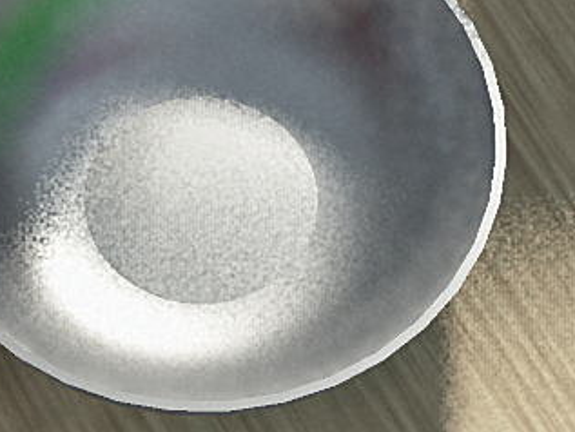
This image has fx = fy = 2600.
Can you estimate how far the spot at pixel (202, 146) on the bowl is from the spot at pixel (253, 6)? 5 cm
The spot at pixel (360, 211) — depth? 83 cm
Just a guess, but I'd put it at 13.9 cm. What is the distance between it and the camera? 83 cm
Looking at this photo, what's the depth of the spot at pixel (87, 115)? 84.3 cm
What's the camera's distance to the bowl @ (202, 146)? 84 cm
